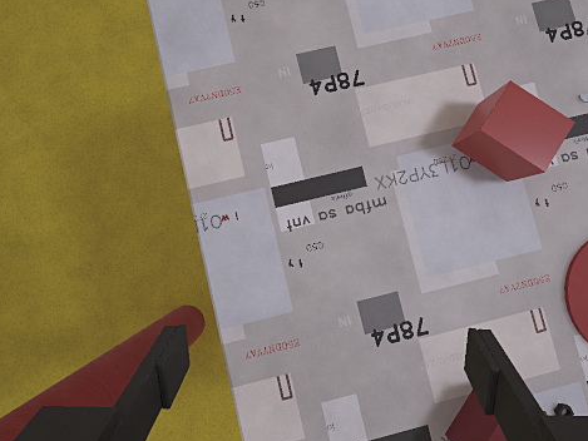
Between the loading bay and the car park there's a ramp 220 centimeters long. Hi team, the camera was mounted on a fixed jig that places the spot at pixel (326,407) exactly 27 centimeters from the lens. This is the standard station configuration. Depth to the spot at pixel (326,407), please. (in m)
0.27 metres
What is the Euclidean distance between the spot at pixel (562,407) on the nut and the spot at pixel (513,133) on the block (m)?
About 0.175 metres
